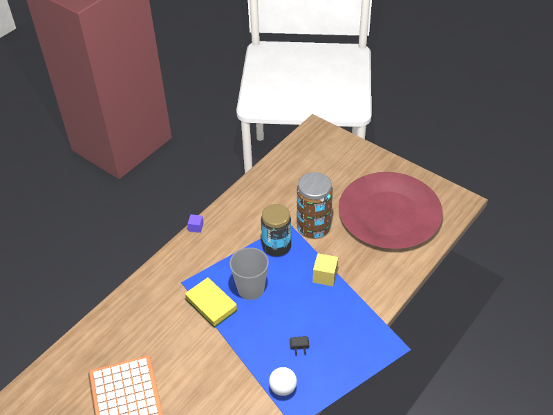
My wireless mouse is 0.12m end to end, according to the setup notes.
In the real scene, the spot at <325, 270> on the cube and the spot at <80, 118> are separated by 1.45m, point to point.
